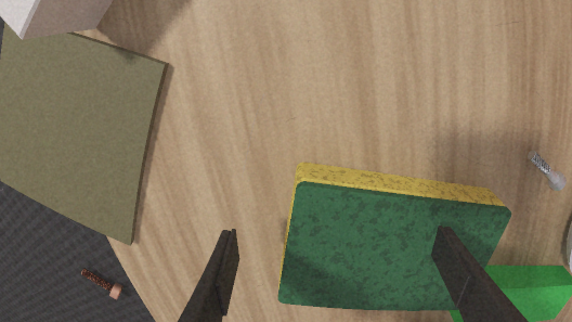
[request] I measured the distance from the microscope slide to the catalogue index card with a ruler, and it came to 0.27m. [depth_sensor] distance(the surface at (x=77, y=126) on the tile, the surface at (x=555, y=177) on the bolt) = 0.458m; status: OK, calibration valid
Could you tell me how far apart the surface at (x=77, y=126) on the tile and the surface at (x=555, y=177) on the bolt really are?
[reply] 0.458m.
